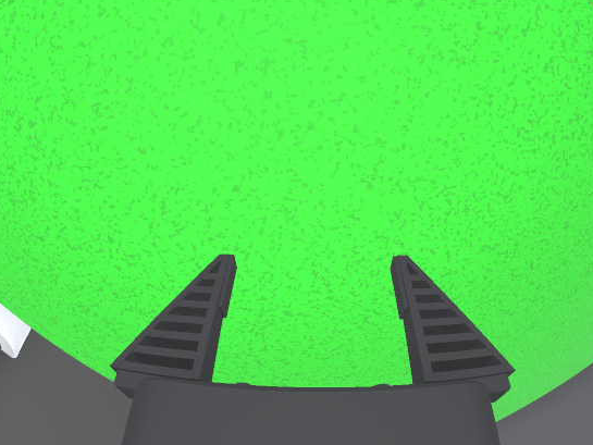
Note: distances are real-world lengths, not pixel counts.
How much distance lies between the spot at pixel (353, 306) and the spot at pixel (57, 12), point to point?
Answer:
12.1 inches
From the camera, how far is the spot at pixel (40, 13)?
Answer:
5.2 inches
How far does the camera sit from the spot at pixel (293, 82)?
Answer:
6.9 inches
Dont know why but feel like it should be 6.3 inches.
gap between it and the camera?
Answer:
6.9 inches
